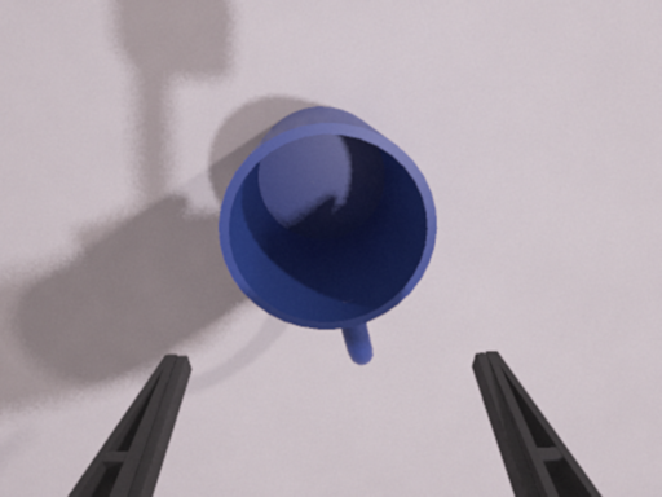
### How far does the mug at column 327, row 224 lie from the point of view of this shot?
roughly 0.212 meters

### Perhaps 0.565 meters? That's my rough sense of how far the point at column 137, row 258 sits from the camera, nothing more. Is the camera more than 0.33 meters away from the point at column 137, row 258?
no

